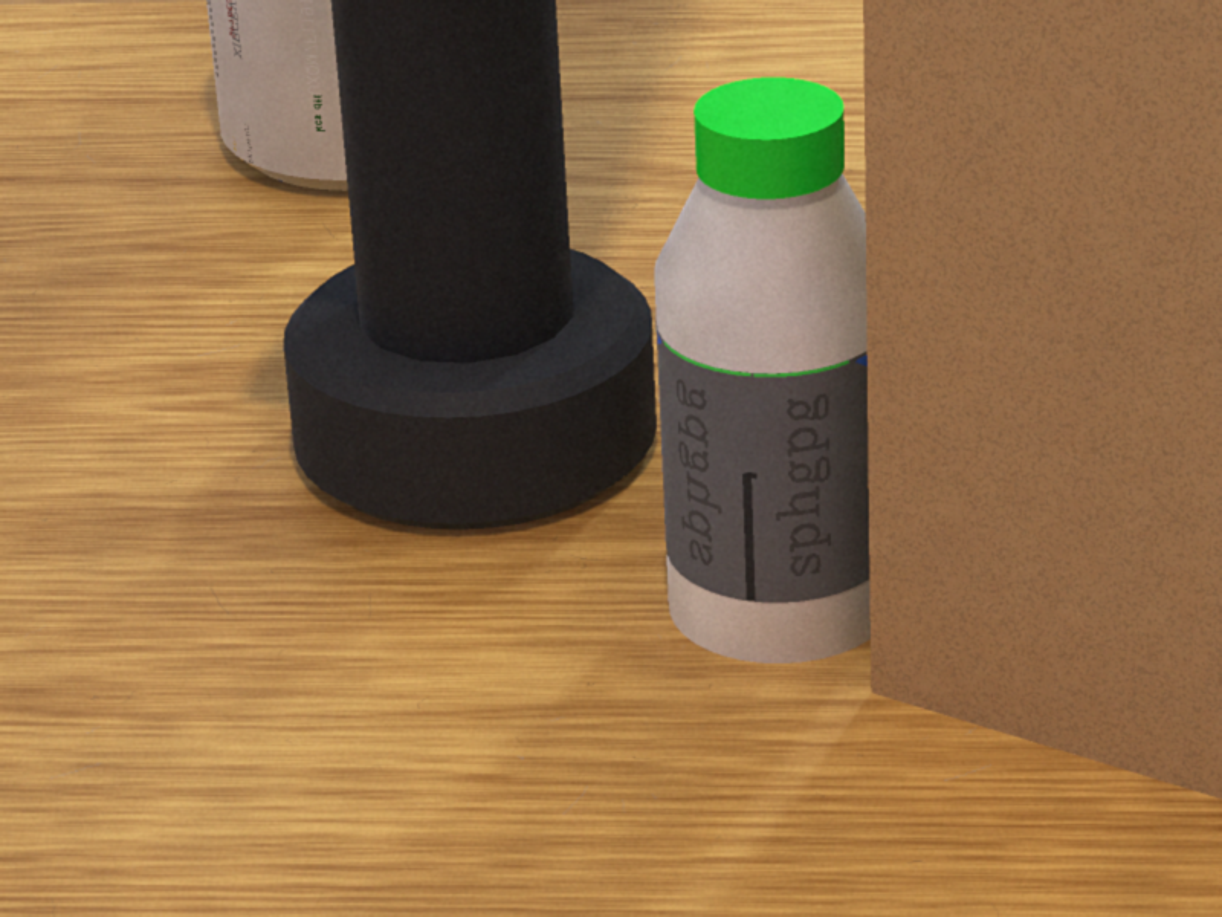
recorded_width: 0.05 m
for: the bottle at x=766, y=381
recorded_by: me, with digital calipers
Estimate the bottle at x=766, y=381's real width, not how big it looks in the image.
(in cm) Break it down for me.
Physical size ≈ 5.0 cm (given)
Answer: 5.0 cm
